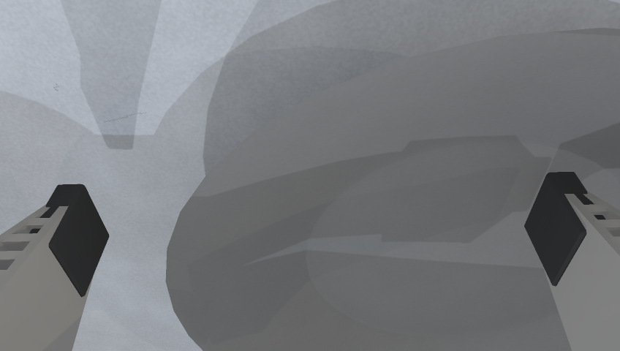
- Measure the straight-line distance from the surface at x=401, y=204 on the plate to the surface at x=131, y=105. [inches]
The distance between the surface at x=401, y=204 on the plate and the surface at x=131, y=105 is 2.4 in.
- 2.4 in.
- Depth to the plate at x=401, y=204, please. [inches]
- 4 in.
